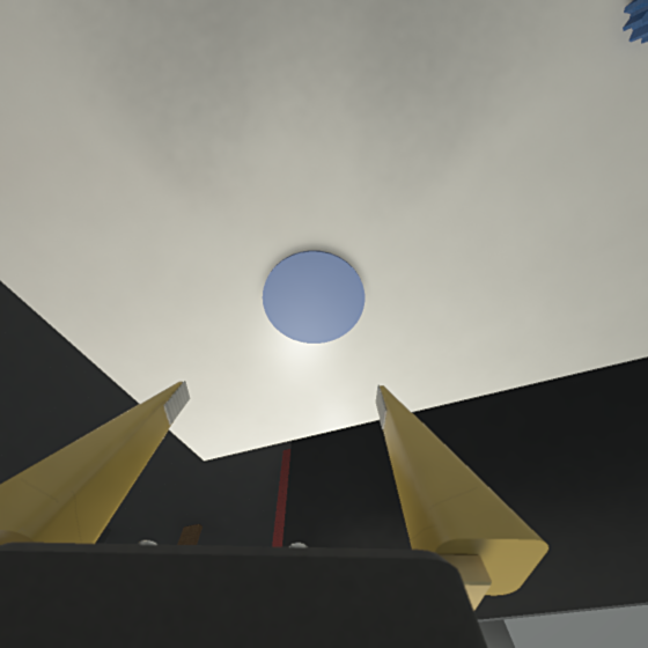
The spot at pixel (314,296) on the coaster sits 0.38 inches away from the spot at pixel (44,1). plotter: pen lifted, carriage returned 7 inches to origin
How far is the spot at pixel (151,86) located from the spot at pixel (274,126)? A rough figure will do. 3 inches
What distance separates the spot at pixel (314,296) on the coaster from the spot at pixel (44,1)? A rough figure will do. 0.38 inches can't be right. It looks like about 9 inches.
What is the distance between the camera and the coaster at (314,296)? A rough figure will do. 9 inches
